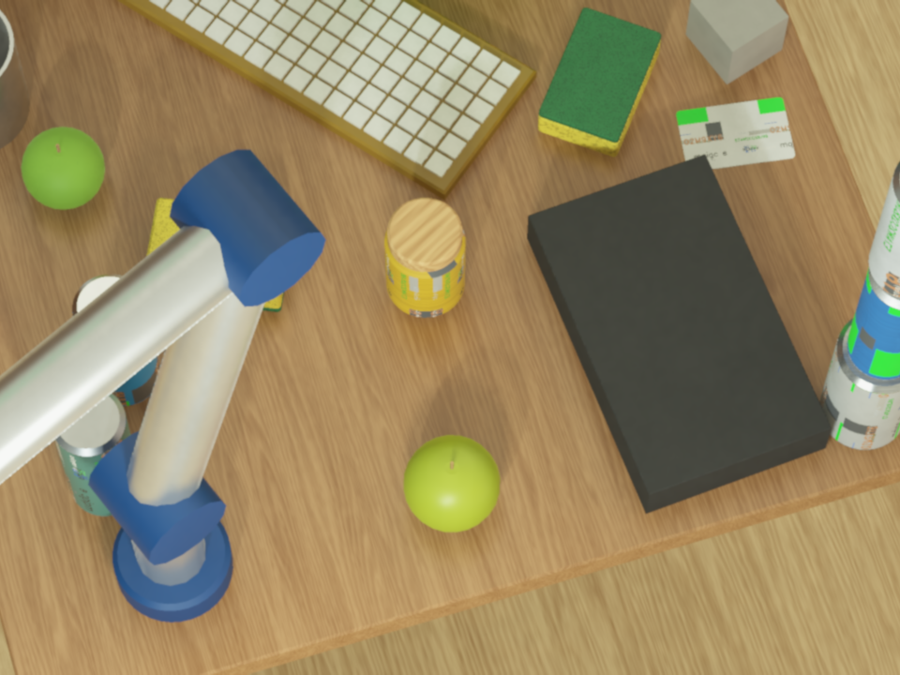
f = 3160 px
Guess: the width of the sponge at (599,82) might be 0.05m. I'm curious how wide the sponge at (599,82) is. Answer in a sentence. Width-wise, the sponge at (599,82) comes in at 0.07m.
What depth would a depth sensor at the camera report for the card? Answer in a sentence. The distance from the camera to the card is 2.48m.
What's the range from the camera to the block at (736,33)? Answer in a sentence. The block at (736,33) sits 2.46m from the camera.
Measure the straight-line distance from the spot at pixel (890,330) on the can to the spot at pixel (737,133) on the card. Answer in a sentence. The 3D distance between the spot at pixel (890,330) on the can and the spot at pixel (737,133) on the card comes to 0.34m.
